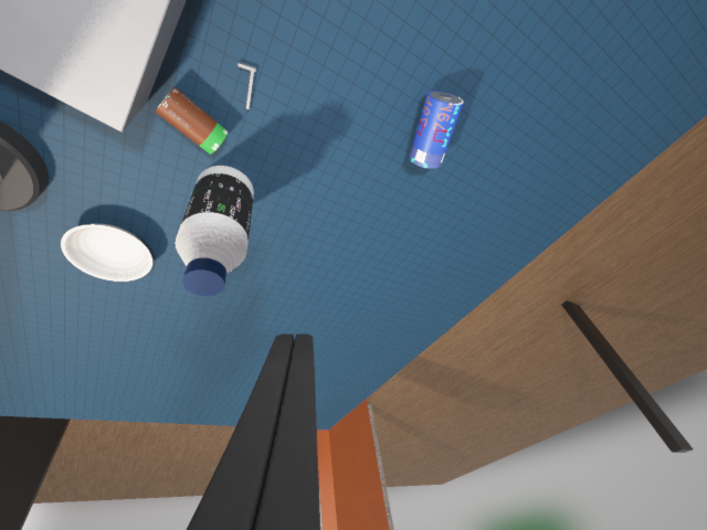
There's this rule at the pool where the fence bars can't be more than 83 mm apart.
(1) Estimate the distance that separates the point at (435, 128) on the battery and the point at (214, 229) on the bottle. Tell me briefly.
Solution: Looks like 210 mm.
